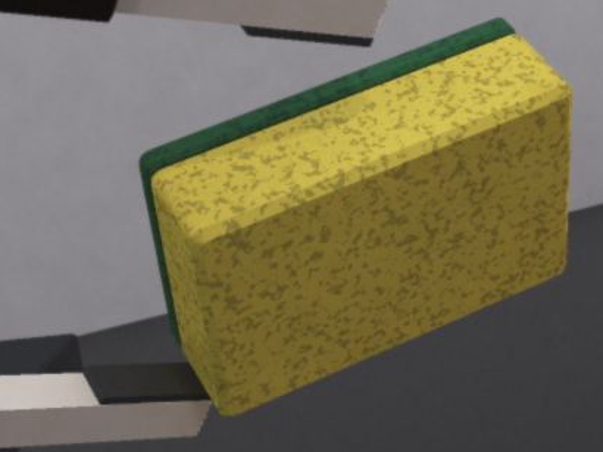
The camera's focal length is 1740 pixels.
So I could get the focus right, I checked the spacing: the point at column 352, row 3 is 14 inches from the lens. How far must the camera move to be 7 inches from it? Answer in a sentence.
That would be 7 inches.
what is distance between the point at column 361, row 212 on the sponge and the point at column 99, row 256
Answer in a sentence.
Measured point to point, the point at column 361, row 212 on the sponge and the point at column 99, row 256 are 148.9 inches apart.
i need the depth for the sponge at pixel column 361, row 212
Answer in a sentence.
In camera coordinates, the sponge at pixel column 361, row 212 has a depth of 15 inches.
